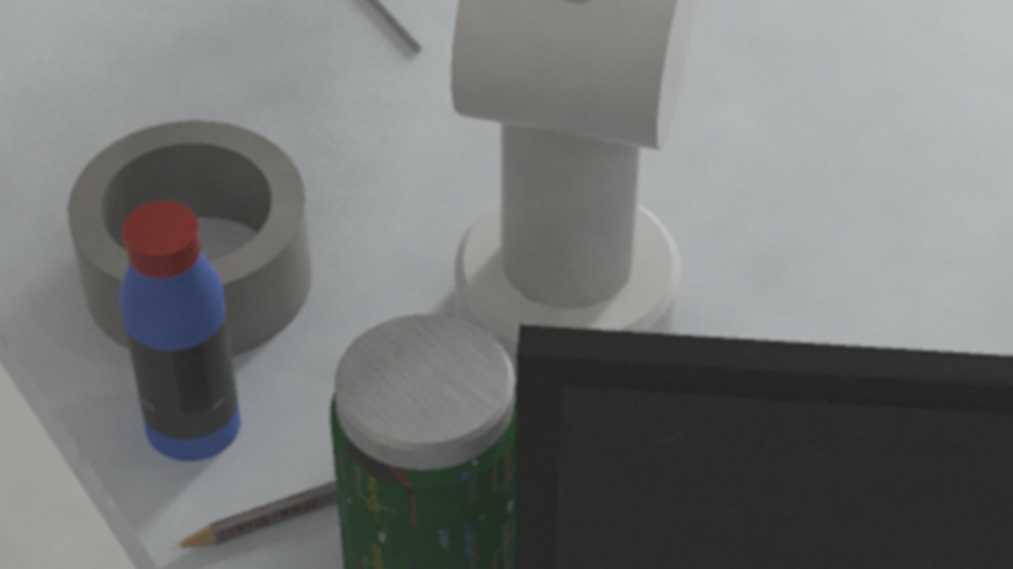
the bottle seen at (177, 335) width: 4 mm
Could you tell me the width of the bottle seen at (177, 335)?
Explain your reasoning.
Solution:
4 mm can't be right, so I'll go by the picture.
Distance from the camera ≈ 95.4 cm
Edges: (127, 340), (225, 322)
Span in the image = √((225 − 127)² + (340 − 322)²) = 100 px
Focal length ≈ 2330 px
Physical span = distance from the camera × span in the image ÷ focal length = 95.4 × 100 ÷ 2330 = 4.1 cm
